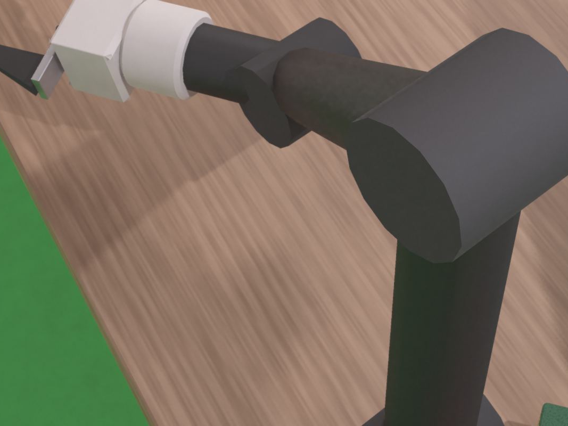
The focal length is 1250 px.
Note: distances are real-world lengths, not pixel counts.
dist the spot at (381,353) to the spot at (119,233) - 19.5 cm.
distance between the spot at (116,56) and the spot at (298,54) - 13.2 cm.
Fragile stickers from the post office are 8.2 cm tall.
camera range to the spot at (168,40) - 77.1 cm.
